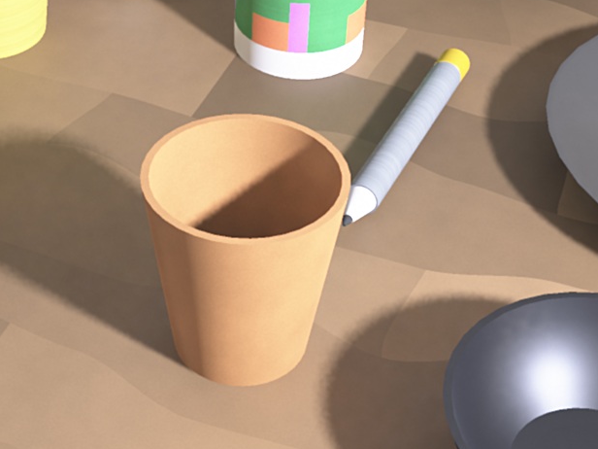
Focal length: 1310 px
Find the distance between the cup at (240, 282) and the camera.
45.4 centimetres
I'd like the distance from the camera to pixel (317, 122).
63.3 centimetres
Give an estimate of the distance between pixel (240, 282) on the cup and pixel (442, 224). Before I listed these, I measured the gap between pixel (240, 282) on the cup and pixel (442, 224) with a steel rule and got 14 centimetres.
14 centimetres
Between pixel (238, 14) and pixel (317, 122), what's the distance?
7 centimetres
